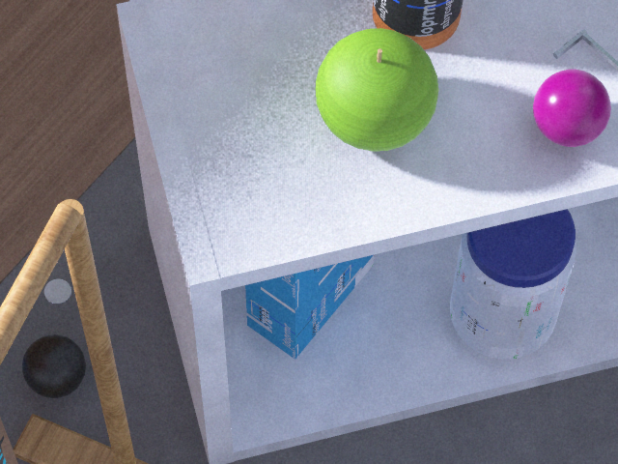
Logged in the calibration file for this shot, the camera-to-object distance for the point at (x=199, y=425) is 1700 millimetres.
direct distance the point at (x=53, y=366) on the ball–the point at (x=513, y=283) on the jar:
393 millimetres
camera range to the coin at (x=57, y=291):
1757 millimetres
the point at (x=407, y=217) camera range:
1381 millimetres
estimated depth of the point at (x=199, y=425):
1700 millimetres
